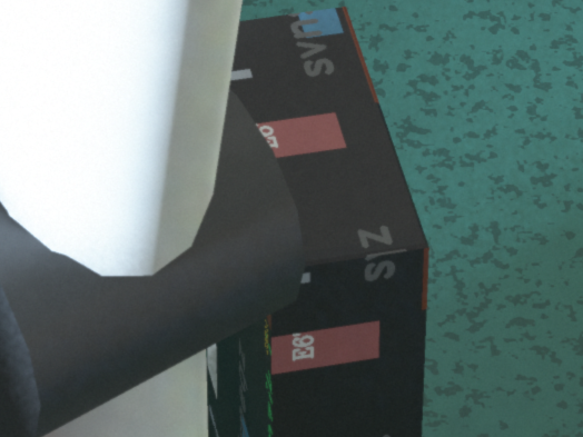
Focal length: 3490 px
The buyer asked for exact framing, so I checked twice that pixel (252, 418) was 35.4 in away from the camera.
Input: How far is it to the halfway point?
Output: 17.7 in.
